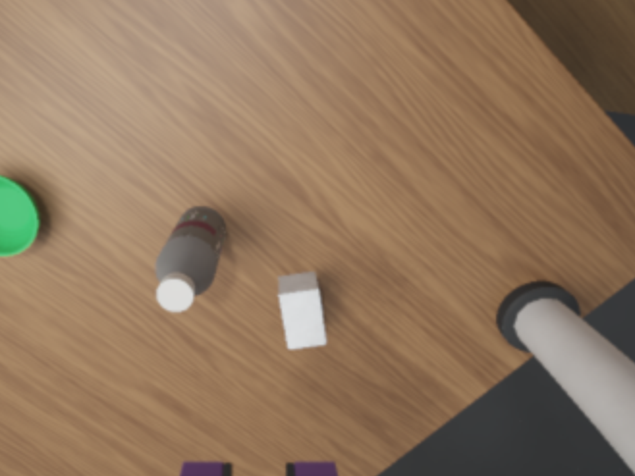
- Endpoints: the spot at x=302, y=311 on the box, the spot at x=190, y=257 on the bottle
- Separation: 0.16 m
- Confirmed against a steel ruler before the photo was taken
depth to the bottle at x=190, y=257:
0.39 m
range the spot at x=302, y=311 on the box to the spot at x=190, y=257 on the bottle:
0.16 m
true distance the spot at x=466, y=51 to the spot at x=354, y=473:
0.54 m
